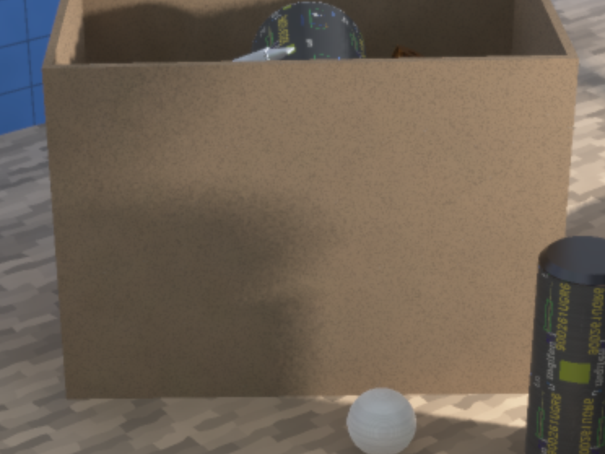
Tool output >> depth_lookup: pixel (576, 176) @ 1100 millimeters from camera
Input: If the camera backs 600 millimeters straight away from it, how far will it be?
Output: 1700 millimeters
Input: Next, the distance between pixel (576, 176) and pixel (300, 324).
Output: 317 millimeters
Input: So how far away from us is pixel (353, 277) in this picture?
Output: 838 millimeters
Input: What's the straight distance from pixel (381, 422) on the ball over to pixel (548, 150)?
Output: 150 millimeters
